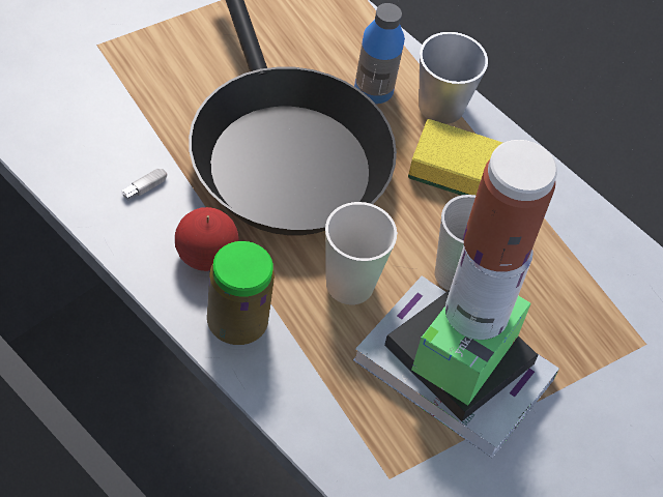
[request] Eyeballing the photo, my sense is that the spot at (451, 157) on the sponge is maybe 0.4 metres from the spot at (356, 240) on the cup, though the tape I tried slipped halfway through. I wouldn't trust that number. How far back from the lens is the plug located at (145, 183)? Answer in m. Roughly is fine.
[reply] Approx. 1.7 metres.
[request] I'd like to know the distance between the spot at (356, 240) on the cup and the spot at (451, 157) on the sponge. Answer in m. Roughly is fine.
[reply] Approx. 0.2 metres.
